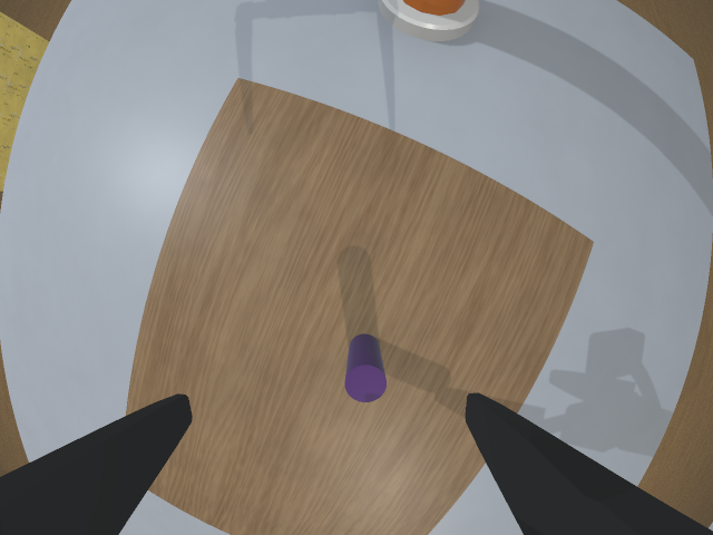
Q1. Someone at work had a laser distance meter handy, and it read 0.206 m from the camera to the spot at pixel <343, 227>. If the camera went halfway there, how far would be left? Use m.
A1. It works out to 0.103 m.

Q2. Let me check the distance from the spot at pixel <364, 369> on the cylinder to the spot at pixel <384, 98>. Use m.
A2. 0.175 m

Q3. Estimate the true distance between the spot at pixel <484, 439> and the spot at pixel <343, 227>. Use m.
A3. It comes to 0.158 m.

